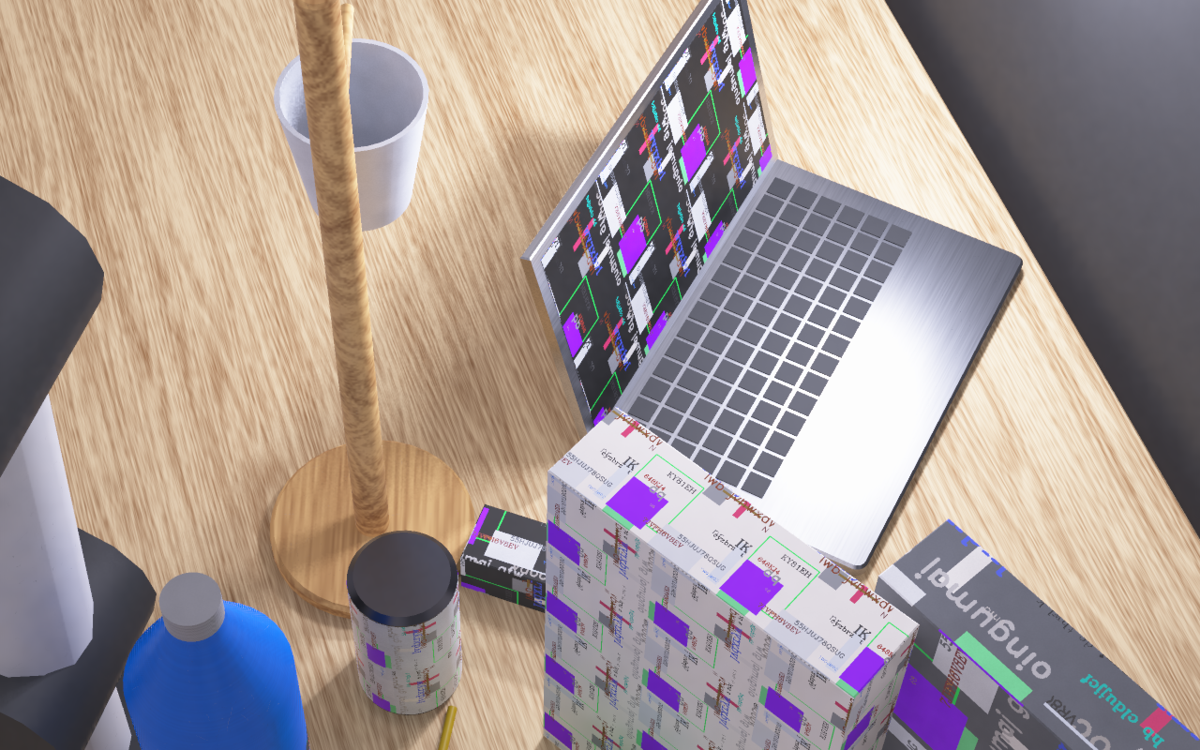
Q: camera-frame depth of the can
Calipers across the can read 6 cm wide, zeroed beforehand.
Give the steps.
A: Physical span = 6.0 cm (as stated)
Edges: (351, 625), (459, 620)
Span in the image = √((459 − 351)² + (625 − 620)²) = 108 px
Focal length ≈ 2160 px
Distance = focal length × physical span ÷ span in the image = 2160 × 6.0 ÷ 108 = 120.0 cm
